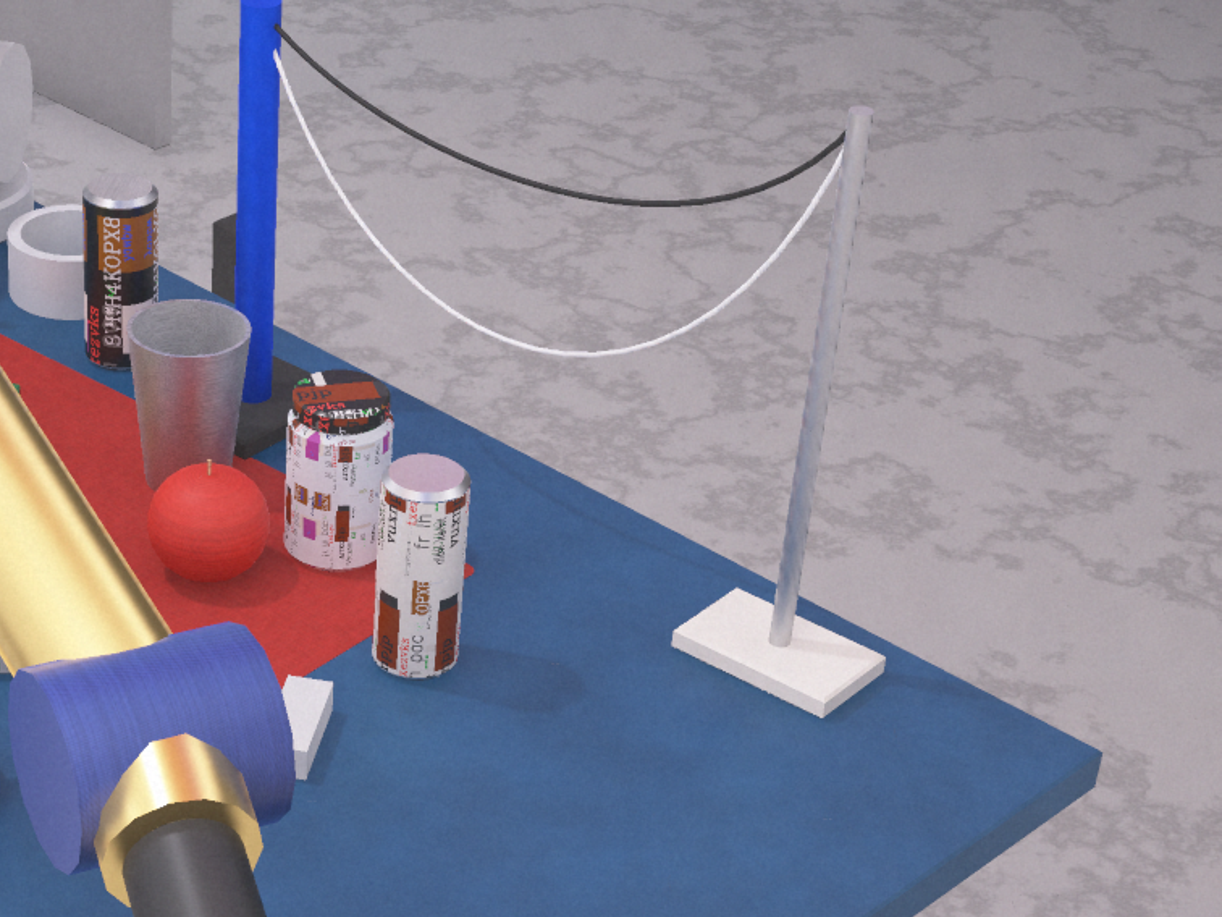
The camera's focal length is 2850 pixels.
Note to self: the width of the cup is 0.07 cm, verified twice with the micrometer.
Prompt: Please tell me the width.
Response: I think there's been a mix-up: it looks like 0.07 m, not 0.07 cm.

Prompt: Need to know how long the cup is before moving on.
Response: 0.11 m.

